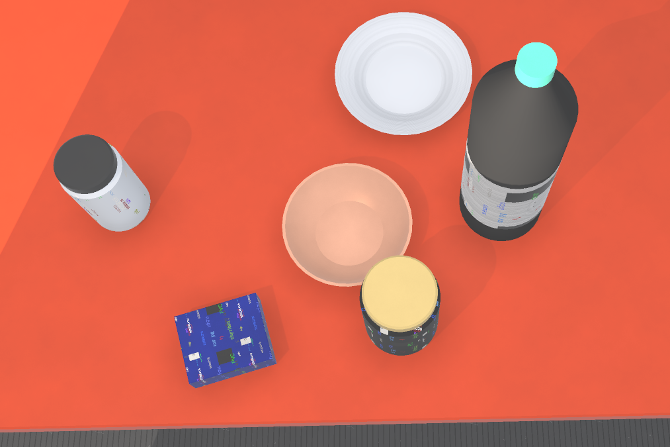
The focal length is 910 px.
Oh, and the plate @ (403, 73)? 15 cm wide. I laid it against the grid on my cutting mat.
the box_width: 8.5 cm
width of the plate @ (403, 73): 15 cm
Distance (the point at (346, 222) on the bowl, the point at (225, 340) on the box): 17.4 cm
